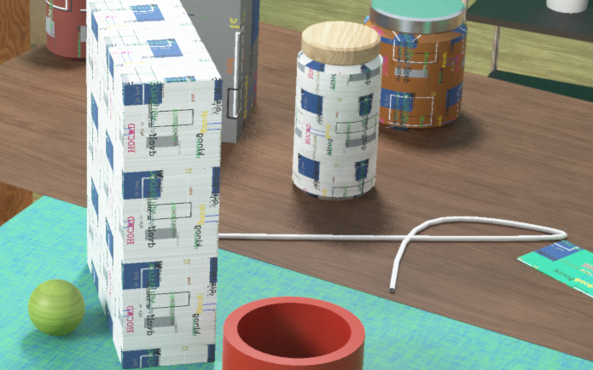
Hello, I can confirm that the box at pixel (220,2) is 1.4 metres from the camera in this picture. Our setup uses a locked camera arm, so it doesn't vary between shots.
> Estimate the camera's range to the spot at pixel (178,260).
1.14 metres
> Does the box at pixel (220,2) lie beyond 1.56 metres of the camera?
no
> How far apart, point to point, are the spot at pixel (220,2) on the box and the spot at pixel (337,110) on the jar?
0.12 metres
